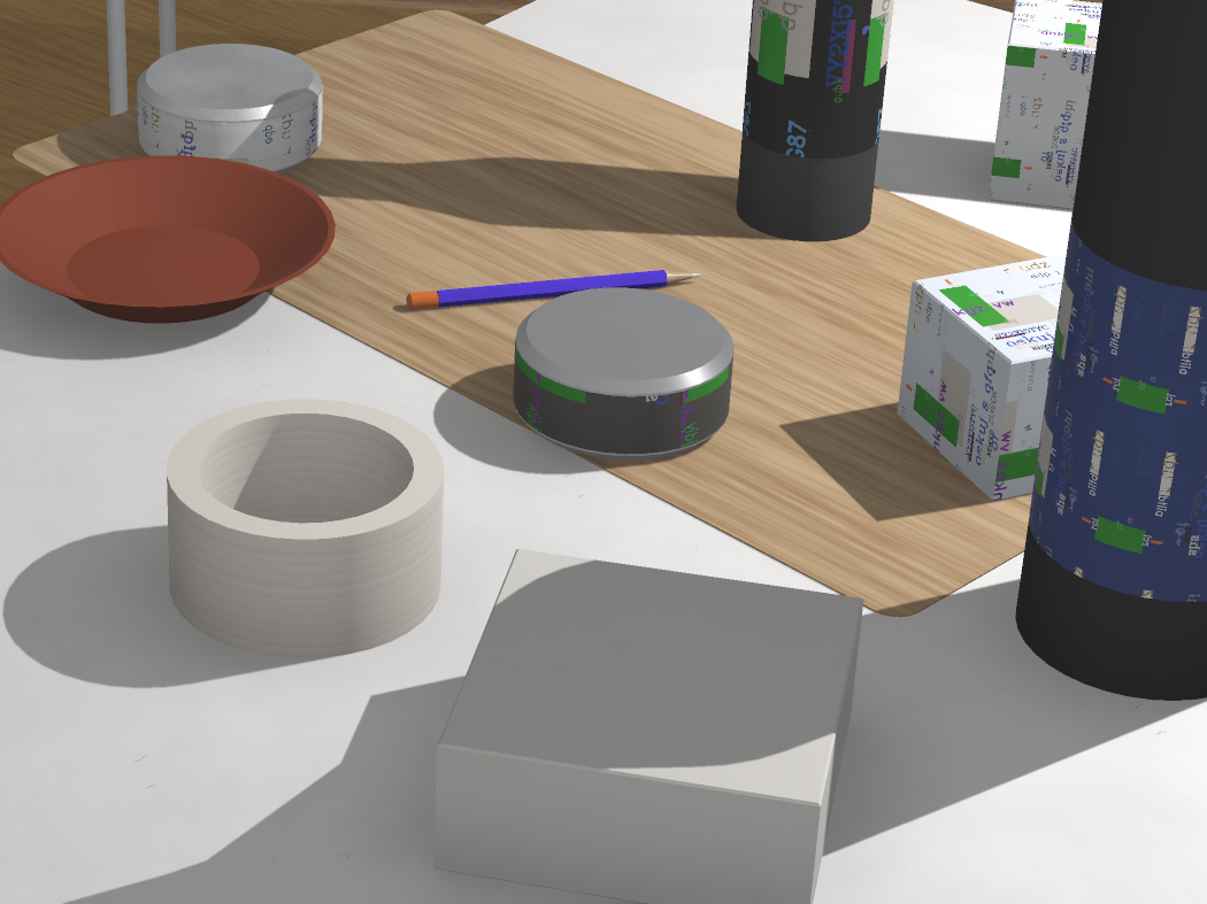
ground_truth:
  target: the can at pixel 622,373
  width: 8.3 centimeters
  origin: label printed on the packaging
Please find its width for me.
8.3 centimeters.

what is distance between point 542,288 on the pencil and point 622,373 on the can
13.4 centimeters.

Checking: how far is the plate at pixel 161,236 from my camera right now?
130 centimeters.

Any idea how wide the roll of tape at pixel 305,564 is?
9.4 centimeters.

